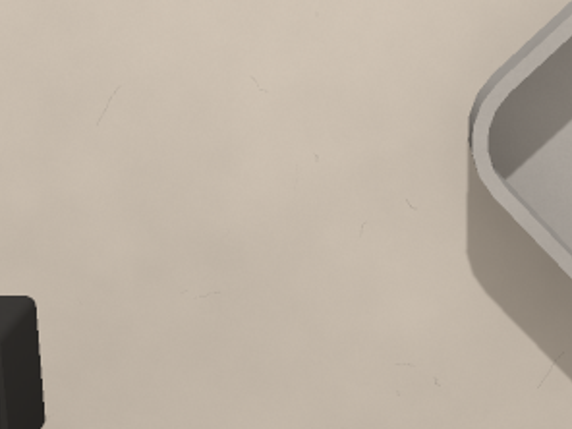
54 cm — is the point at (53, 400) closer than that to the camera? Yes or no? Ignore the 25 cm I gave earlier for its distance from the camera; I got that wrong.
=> Yes.
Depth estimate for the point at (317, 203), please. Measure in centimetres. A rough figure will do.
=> About 31 cm.
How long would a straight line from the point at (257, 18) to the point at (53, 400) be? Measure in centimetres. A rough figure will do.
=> About 14 cm.
